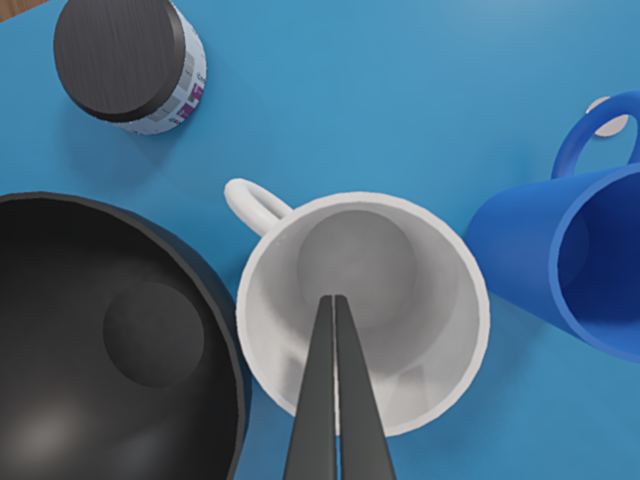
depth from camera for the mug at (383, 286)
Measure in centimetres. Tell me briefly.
20.3 centimeters or so.

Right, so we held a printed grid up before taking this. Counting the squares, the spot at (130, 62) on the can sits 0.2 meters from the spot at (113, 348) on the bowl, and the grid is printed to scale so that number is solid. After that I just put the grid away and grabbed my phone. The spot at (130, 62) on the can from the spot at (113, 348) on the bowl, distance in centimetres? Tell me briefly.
20 centimeters, as you mentioned.

